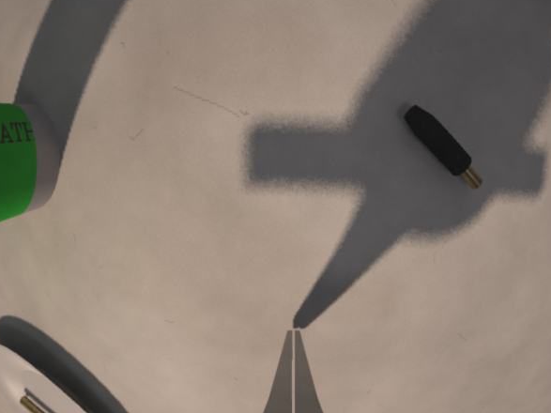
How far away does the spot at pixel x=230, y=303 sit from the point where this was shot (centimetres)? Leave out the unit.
11.7
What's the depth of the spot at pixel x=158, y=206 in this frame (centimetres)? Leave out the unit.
11.1
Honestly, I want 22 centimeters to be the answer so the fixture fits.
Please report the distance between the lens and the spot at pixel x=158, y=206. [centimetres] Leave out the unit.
11.1
